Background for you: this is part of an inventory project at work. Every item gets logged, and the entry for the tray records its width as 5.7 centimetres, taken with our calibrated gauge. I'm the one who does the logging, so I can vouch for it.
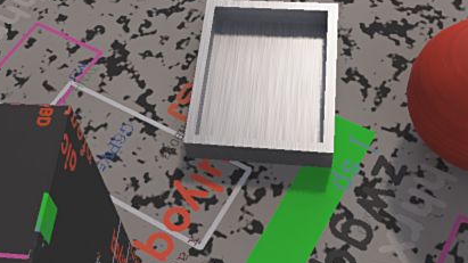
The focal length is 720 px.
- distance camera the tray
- The camera is 30.4 centimetres from the tray.
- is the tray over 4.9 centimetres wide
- Yes.
